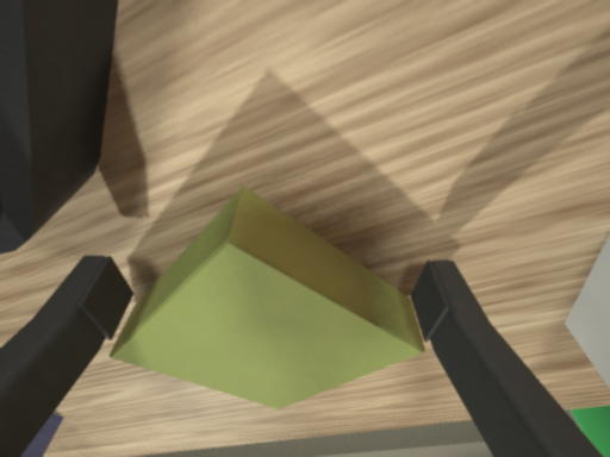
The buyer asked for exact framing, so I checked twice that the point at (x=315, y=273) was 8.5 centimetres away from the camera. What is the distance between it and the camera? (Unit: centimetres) 8.5 centimetres from the camera.
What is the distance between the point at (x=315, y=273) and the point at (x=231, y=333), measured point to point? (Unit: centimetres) 3.6 centimetres
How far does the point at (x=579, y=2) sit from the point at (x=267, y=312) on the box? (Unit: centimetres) Straight line: 9.8 centimetres.
